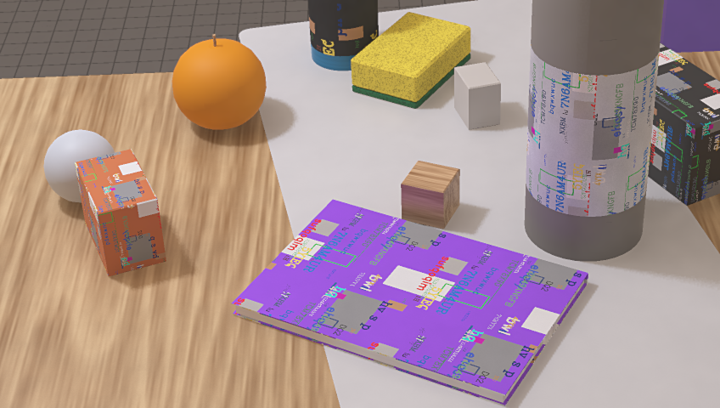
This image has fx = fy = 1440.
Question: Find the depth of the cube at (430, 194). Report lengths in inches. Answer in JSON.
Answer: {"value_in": 42.2}

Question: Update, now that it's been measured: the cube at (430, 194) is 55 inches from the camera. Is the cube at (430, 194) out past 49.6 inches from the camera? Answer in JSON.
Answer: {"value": true}

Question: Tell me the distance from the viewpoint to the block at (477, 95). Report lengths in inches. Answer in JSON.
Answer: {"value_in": 60.7}

